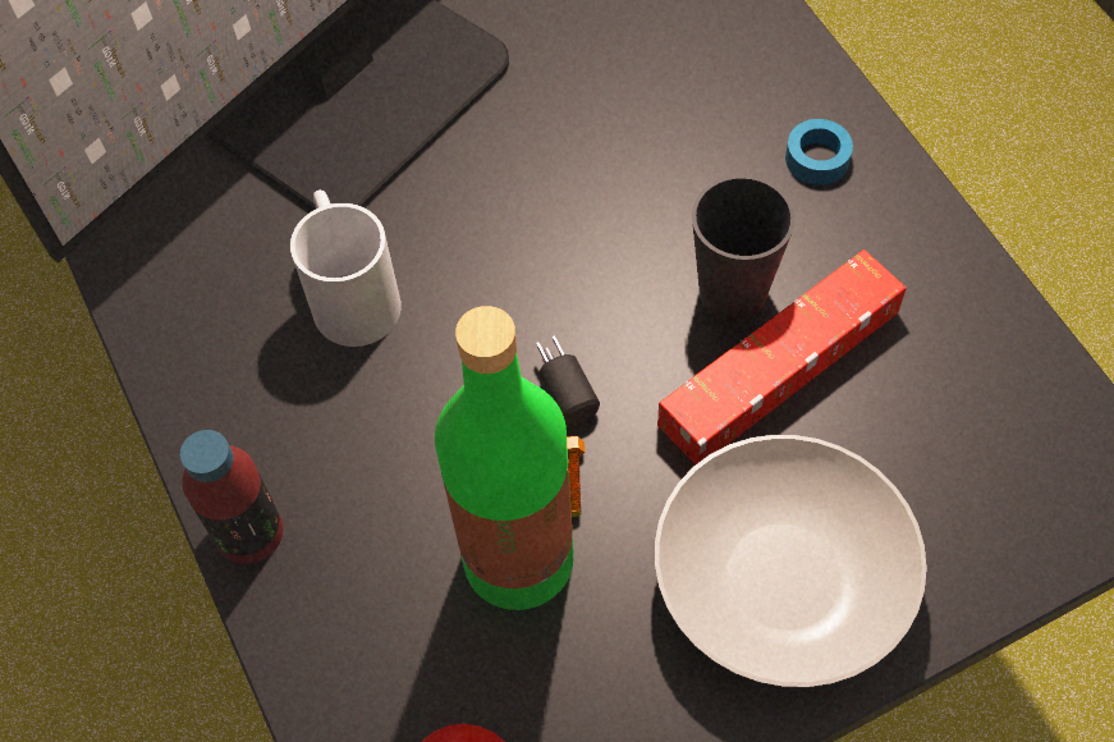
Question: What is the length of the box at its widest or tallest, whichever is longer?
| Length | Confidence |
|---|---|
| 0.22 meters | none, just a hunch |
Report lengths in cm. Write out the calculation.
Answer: Depth ~ 103.7 cm
Endpoints: (672, 439), (891, 275)
Apparent size = sqrt((891 - 672)**2 + (439 - 275)**2) = 274 px
Focal length ~ 1450 px
True size = depth * apparent size / focal length = 103.7 * 274 / 1450 = 19.6 cm
